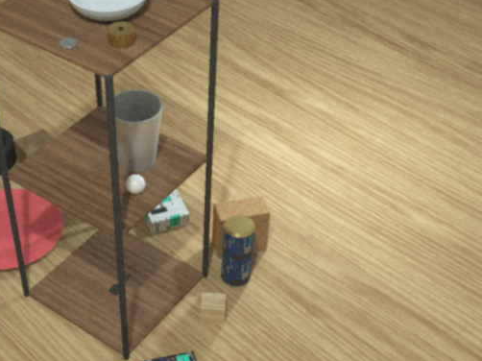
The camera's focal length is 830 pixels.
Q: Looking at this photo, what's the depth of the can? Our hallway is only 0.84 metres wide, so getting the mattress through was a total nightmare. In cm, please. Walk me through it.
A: Real span ~ 4.9 cm
Endpoints: (222, 249), (251, 252)
Apparent span = sqrt((251 - 222)**2 + (252 - 249)**2) = 29 px
Depth = focal length * real span / apparent span = 830 * 4.9 / 29 = 140.2 cm
